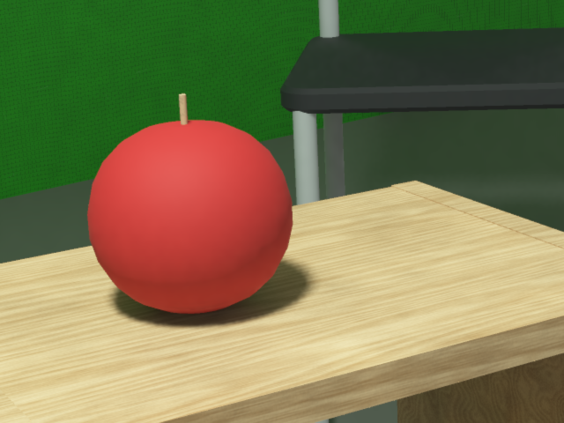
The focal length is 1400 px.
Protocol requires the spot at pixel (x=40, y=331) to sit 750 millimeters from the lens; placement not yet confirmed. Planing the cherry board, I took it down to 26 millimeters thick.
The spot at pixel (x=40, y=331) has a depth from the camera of 478 millimeters.
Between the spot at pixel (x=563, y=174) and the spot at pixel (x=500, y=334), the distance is 2592 millimeters.
